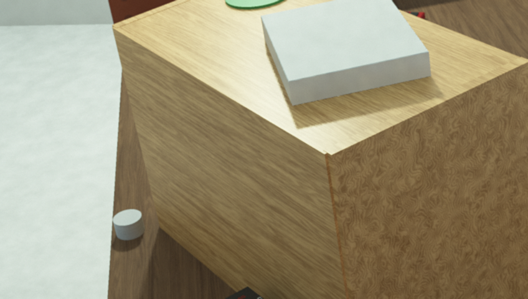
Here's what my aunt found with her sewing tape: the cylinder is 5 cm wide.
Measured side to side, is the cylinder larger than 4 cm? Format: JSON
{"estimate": true}

